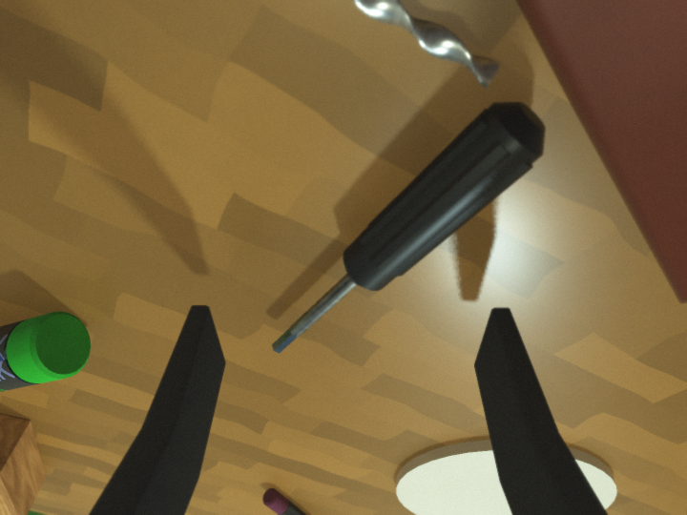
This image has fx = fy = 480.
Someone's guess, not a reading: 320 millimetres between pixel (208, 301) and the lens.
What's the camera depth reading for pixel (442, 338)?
~133 millimetres

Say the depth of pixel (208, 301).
~131 millimetres

